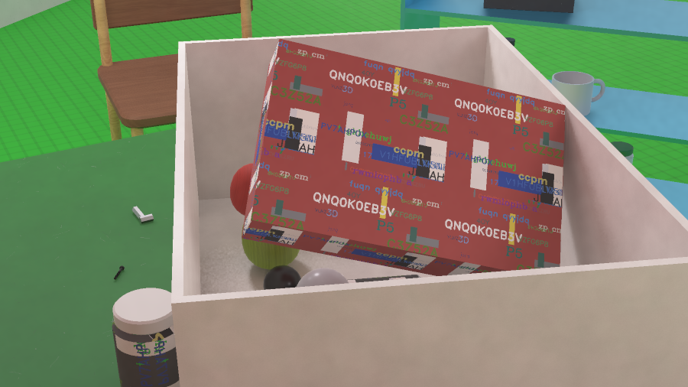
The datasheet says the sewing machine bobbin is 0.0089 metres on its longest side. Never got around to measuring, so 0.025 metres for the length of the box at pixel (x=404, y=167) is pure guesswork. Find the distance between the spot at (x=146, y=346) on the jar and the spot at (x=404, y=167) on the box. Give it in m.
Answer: ~0.291 metres
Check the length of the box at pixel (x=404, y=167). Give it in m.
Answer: ~0.303 metres
